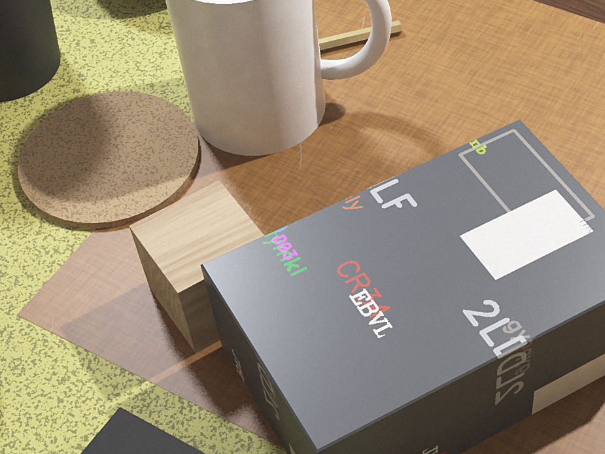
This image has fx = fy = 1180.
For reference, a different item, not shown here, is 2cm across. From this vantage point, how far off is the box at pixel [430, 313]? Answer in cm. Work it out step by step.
True size ≈ 11.6 cm
Endpoints: (375, 185), (506, 427)
Size in pixels = √((506 - 375)² + (427 - 185)²) = 275 px
Depth = focal length · true size / size in pixels = 1180 · 11.6 / 275 = 49.8 cm
